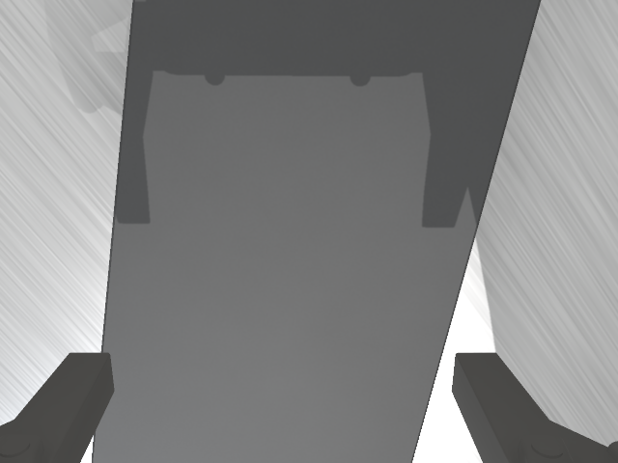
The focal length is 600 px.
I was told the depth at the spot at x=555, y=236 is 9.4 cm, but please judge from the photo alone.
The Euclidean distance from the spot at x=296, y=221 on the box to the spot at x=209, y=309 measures 3.6 cm.
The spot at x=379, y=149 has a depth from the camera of 15.4 cm.
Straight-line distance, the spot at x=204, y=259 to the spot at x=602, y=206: 12 cm.
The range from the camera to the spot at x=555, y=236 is 18.7 cm.
